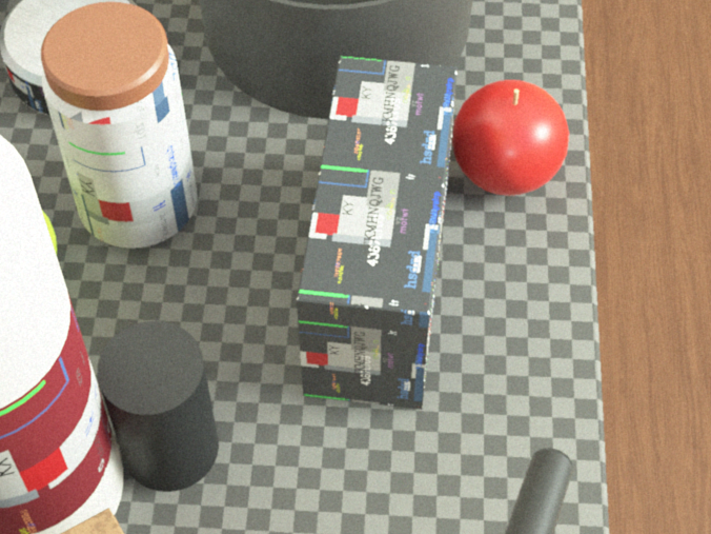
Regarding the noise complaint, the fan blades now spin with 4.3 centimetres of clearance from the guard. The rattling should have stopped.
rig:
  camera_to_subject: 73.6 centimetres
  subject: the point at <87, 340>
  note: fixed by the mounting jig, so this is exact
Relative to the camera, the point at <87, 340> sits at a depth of 73.6 centimetres.
